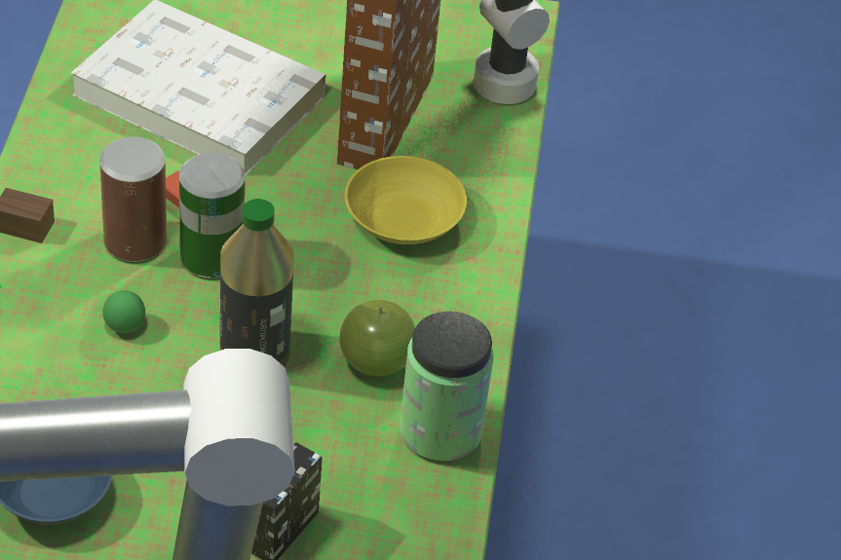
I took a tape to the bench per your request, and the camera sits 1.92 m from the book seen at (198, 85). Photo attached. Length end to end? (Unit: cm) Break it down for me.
Depth = 192.0 cm (given)
Endpoints: (104, 45), (293, 128)
Span in the image = √((293 − 104)² + (128 − 45)²) = 206 px
Focal length ≈ 2050 px
Physical span = depth × span in the image ÷ focal length = 192.0 × 206 ÷ 2050 = 19.3 cm
